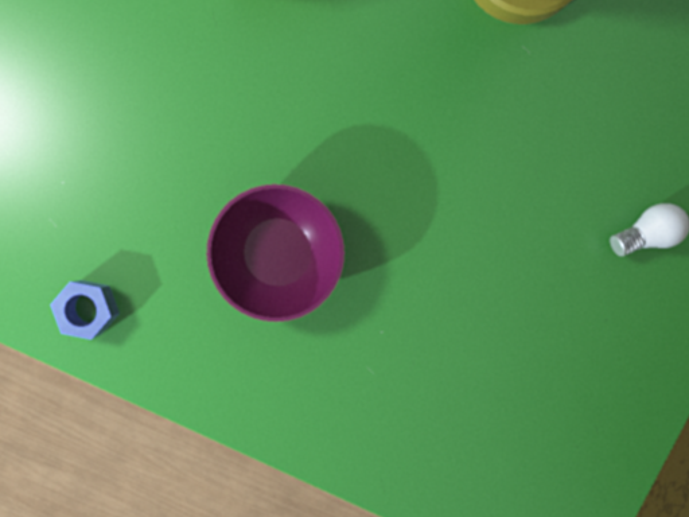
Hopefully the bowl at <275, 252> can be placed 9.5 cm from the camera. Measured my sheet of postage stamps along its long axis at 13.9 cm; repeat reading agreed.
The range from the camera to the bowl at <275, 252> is 43.9 cm.
